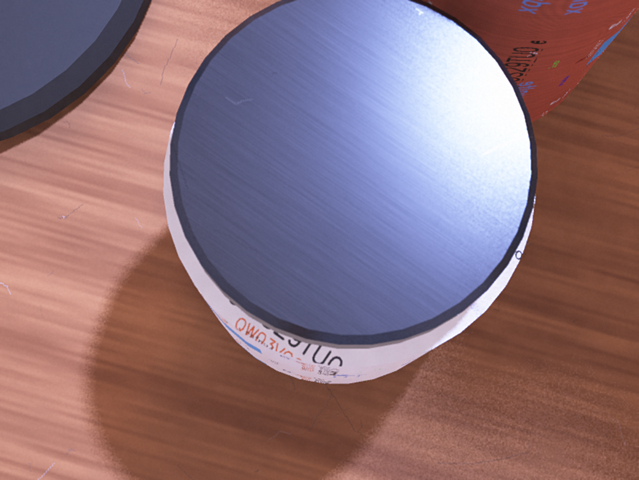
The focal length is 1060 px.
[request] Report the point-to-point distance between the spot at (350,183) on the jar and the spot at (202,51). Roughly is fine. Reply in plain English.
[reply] Straight-line distance, the spot at (350,183) on the jar to the spot at (202,51): 14 centimetres.
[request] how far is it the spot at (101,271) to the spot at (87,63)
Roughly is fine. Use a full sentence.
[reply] The direct distance between the spot at (101,271) and the spot at (87,63) works out to 7 centimetres.
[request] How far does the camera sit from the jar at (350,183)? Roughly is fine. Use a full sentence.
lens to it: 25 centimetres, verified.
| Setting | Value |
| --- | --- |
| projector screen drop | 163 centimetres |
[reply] The jar at (350,183) is at a depth of 25 centimetres.
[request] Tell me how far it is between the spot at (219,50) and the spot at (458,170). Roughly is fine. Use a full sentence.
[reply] Measured point to point, the spot at (219,50) and the spot at (458,170) are 6 centimetres apart.
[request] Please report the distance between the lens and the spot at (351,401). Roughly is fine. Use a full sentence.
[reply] The z-distance from the camera to the spot at (351,401) is 36 centimetres.
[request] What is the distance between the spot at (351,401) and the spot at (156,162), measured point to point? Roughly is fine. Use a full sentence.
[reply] Between the spot at (351,401) and the spot at (156,162), the distance is 11 centimetres.
